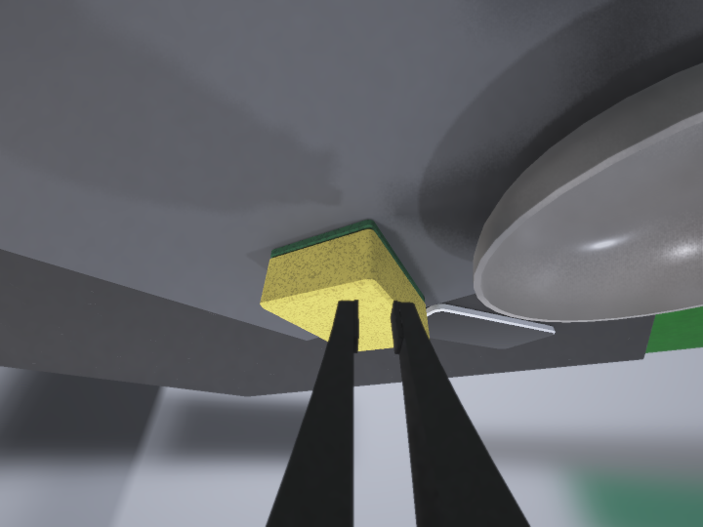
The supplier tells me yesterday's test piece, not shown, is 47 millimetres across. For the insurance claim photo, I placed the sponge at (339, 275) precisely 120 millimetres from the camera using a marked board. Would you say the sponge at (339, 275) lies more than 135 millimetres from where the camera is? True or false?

False

